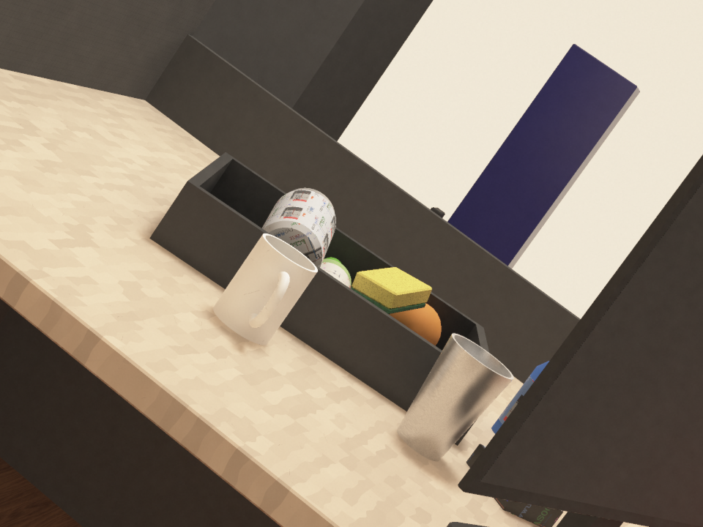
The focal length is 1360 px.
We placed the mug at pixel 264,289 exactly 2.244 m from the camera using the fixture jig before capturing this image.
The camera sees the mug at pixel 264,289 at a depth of 2.244 m.
